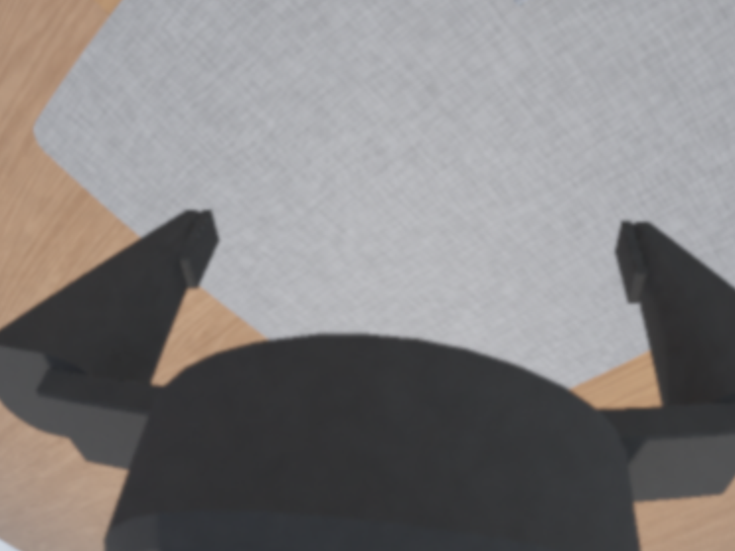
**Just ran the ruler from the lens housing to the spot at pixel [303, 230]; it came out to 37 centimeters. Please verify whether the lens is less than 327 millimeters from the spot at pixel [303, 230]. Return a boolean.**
false

